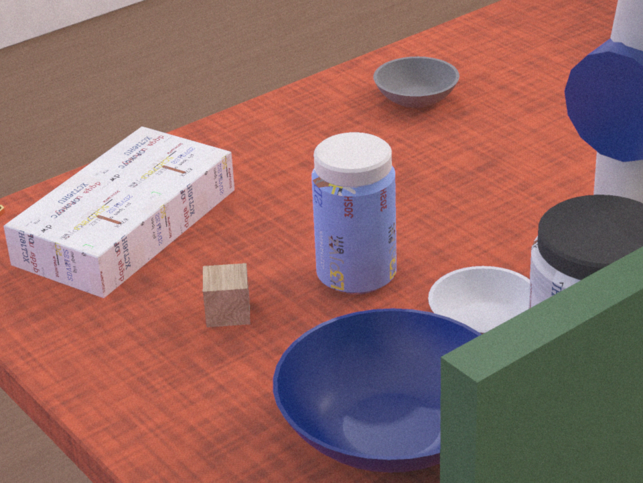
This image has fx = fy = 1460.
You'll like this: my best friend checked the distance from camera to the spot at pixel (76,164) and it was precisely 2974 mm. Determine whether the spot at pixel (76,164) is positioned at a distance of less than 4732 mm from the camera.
yep
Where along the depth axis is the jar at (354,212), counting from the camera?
1219 mm
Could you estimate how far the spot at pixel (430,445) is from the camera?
1101 mm
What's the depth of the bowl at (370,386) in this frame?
1160 mm
